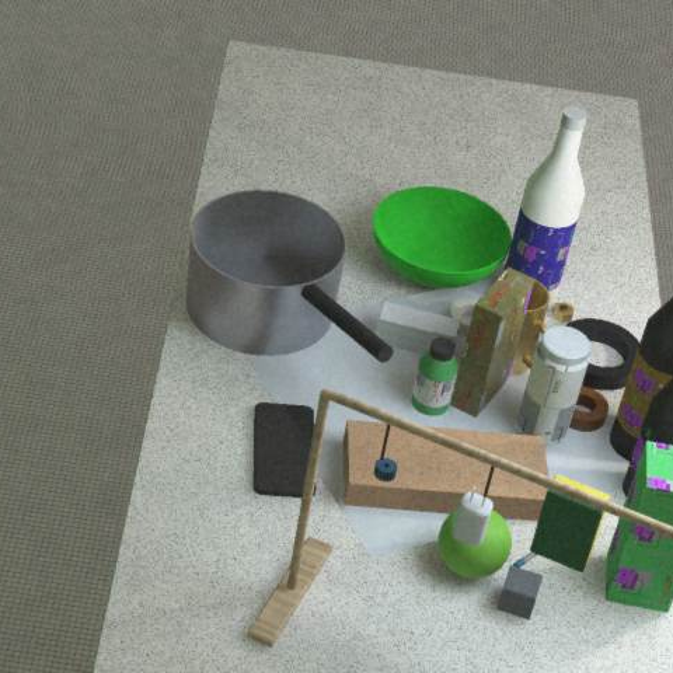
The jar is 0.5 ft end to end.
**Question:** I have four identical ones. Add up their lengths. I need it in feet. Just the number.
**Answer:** 2

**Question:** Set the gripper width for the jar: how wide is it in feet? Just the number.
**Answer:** 0.2

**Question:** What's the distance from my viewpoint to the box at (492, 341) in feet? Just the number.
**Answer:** 7.4

